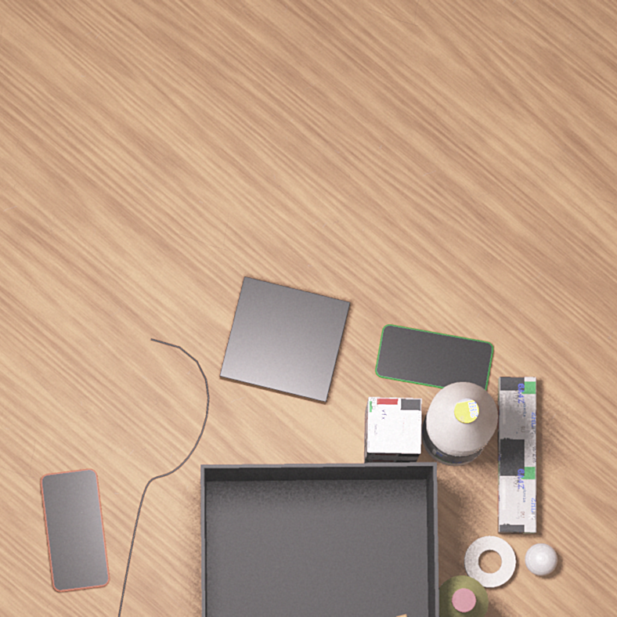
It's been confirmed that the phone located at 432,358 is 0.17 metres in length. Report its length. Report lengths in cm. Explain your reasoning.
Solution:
Real size ~ 17.0 cm (from the question)
No estimate is needed, so the answer is 17.0 cm.
